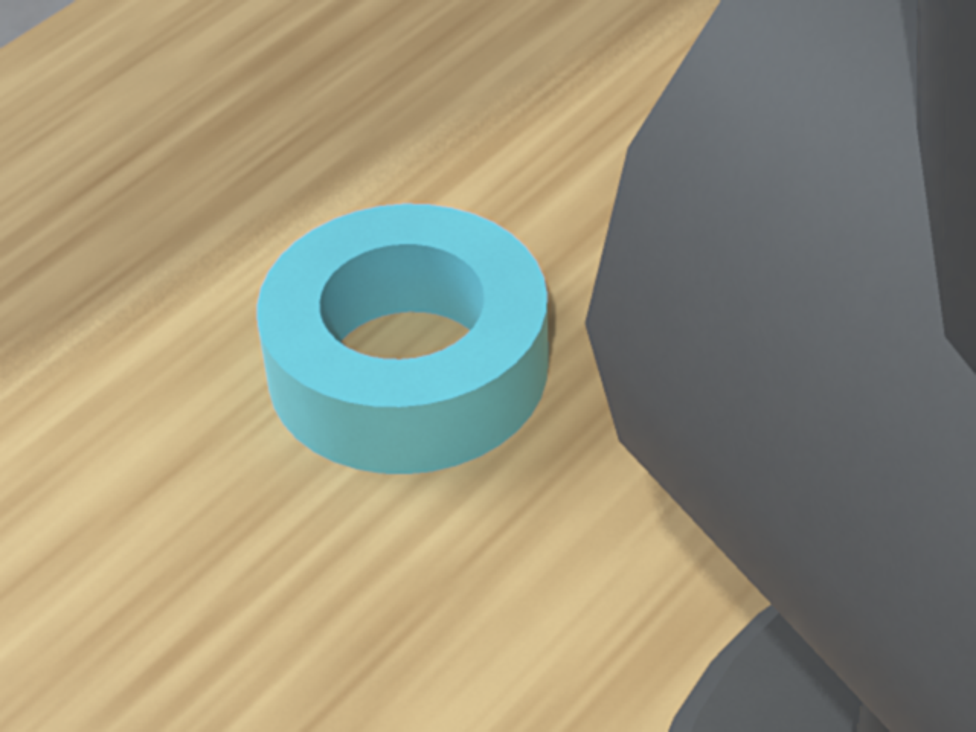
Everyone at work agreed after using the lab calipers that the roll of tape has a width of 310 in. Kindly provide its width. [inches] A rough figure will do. Roughly 2 in. The 310 in figure must have the wrong number or unit.
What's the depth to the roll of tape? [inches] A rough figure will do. Estimated at 14 in.
